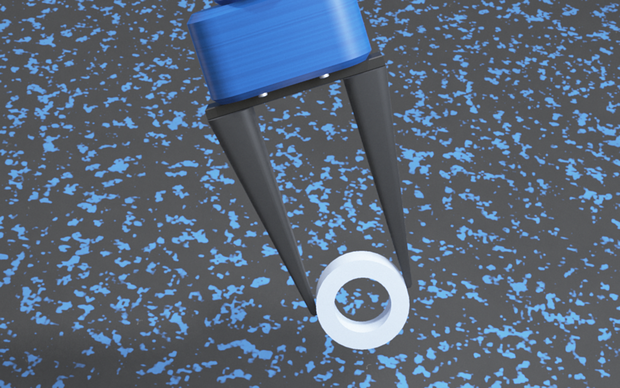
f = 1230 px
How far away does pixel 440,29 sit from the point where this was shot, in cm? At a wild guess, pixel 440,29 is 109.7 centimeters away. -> 136.2 centimeters.
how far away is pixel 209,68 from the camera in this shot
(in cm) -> 65 centimeters.
